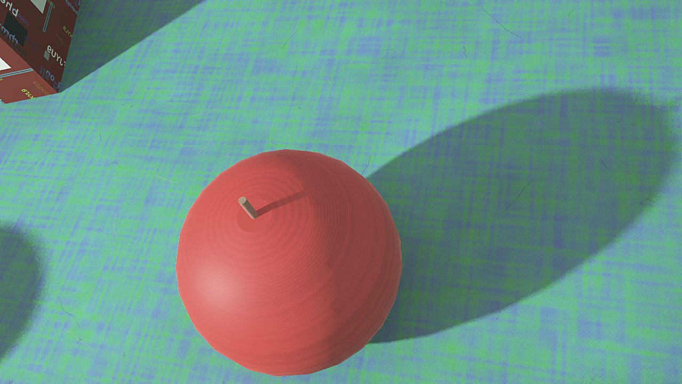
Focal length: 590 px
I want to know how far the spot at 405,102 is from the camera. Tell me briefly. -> The spot at 405,102 sits about 28.6 centimetres away.
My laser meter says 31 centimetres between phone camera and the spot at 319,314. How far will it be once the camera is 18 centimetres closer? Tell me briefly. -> It works out to 13 centimetres.
